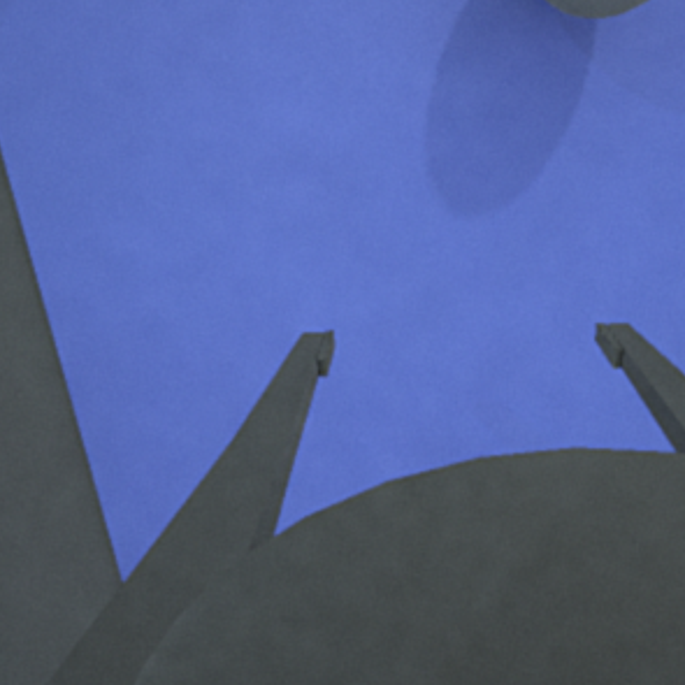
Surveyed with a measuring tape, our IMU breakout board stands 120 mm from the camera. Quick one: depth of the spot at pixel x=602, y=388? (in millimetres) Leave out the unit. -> 213
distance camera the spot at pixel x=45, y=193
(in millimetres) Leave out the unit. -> 172
